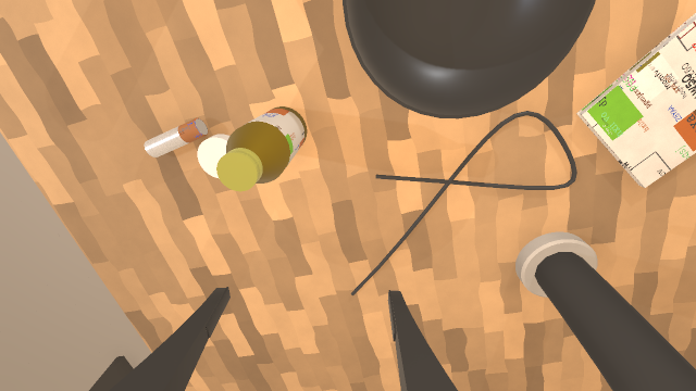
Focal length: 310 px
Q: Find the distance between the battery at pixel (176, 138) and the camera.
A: 347 millimetres
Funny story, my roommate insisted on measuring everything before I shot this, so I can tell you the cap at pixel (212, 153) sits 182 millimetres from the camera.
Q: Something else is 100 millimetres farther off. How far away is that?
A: 282 millimetres
